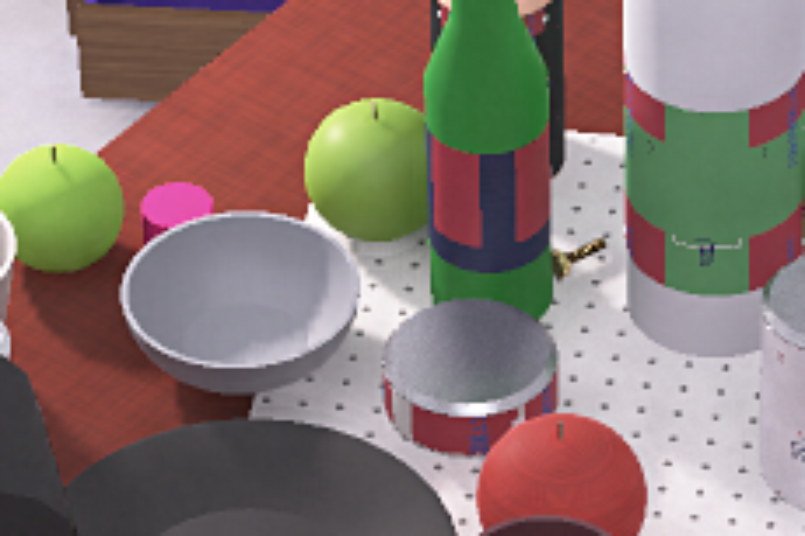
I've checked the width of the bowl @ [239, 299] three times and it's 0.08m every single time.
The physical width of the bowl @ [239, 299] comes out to 0.08m.
